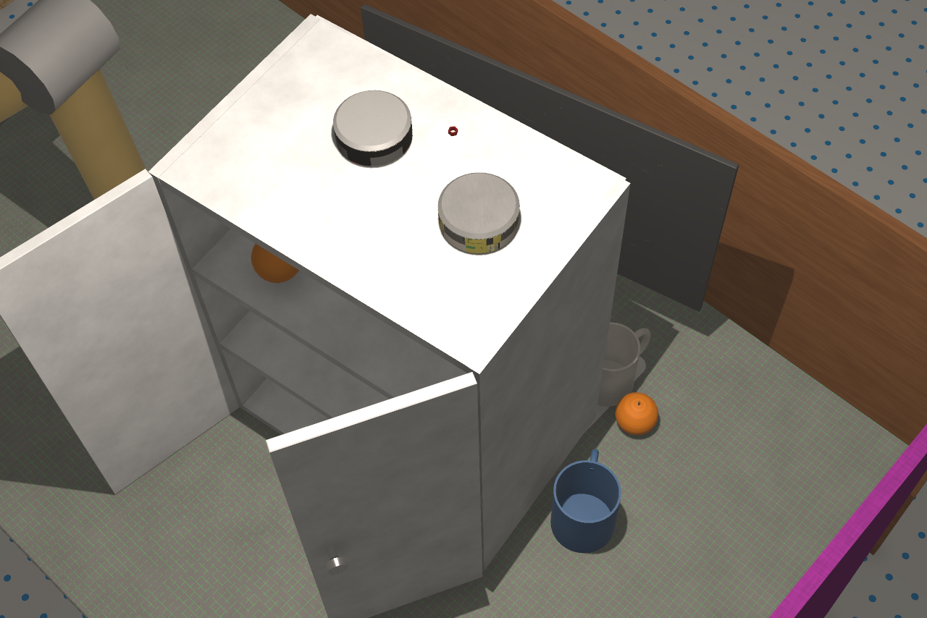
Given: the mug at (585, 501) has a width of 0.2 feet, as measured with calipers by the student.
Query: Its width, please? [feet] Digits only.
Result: 0.2
